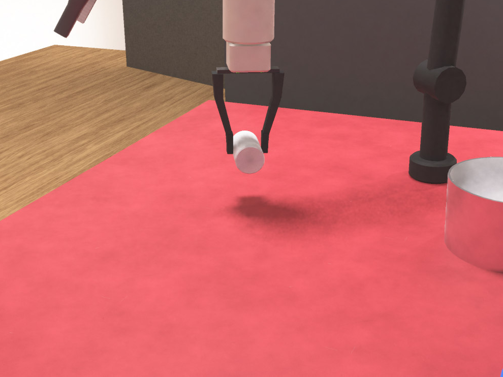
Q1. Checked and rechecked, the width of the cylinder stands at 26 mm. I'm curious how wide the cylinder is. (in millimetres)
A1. 26 mm.

